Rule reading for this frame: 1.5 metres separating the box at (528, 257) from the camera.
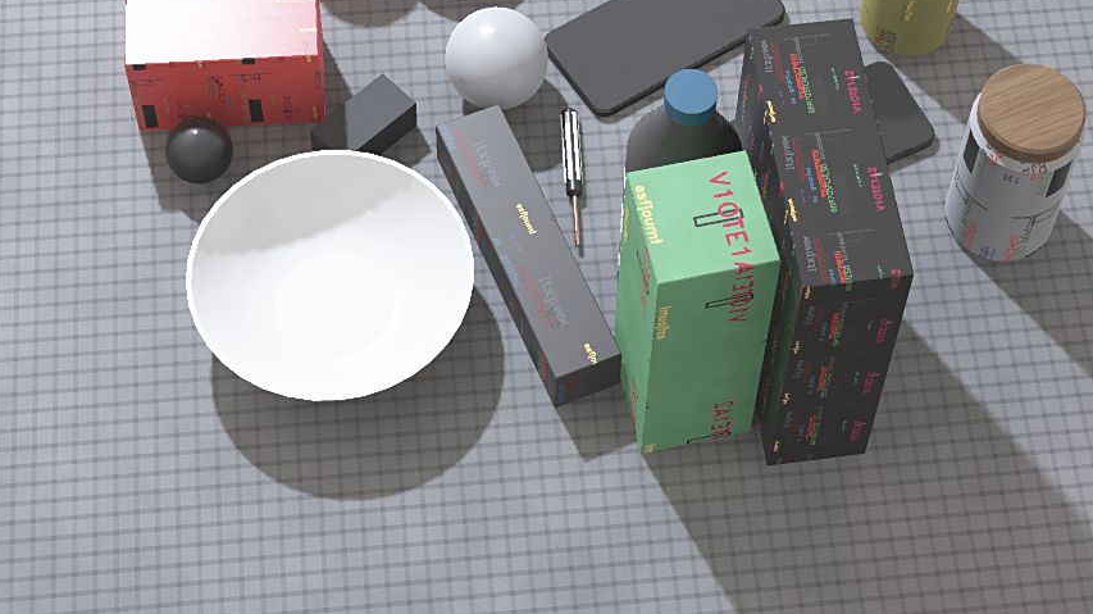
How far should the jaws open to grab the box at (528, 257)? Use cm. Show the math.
Distance: about 150.0 cm (as stated)
Opposite edges: (491, 271), (564, 237)
Apparent size = sqrt((564 - 491)^2 + (271 - 237)^2) = 81 px
Focal length: about 2570 px
Real size = distance * apparent size / focal length = 150.0 * 81 / 2570 = 4.7 cm
